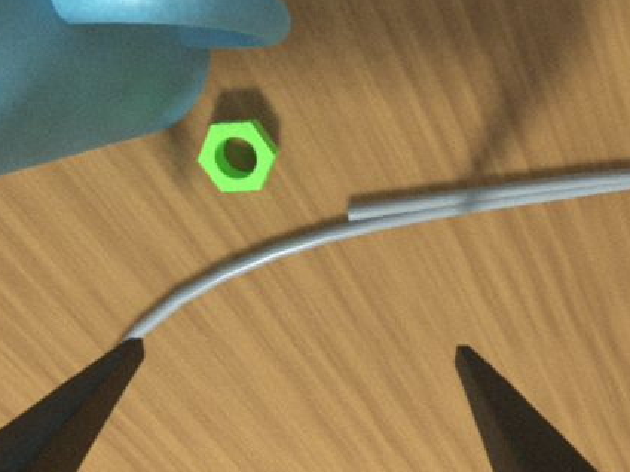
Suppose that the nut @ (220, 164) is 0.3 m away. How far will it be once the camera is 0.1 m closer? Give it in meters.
0.2 m

